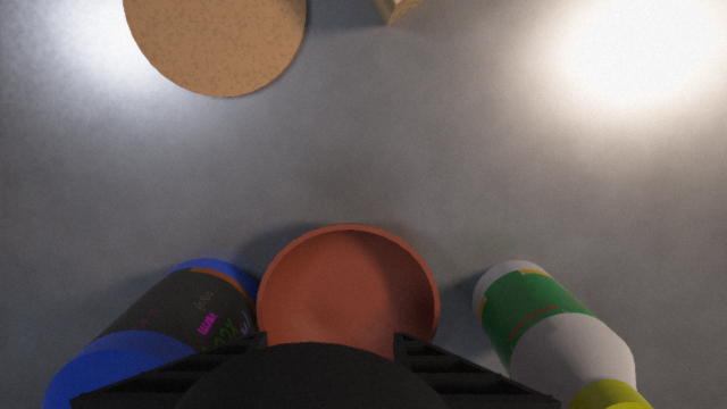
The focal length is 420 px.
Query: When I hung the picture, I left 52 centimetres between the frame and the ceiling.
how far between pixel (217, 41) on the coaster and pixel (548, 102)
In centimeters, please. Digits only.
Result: 18.5
